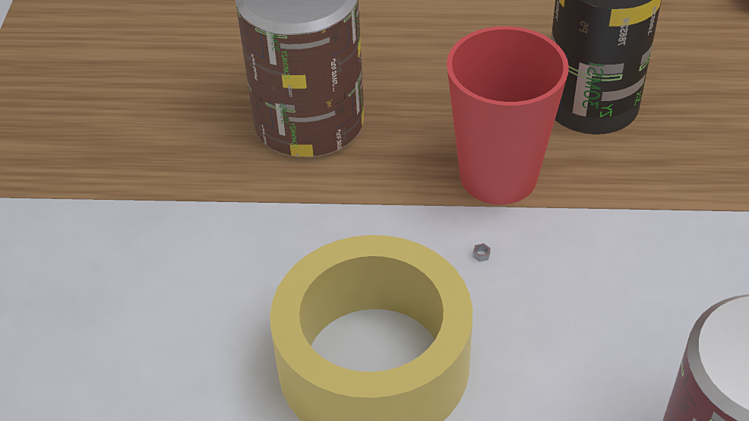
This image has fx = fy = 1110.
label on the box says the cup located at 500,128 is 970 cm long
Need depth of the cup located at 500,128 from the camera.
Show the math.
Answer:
970 cm can't be right, so I'll go by the picture.
Physical size ~ 10.6 cm
Endpoints: (470, 194), (518, 27)
Size in pixels = sqrt((518 - 470)**2 + (194 - 27)**2) = 174 px
Distance from the camera = focal length * physical size / size in pixels = 1110 * 10.6 / 174 = 67.6 cm
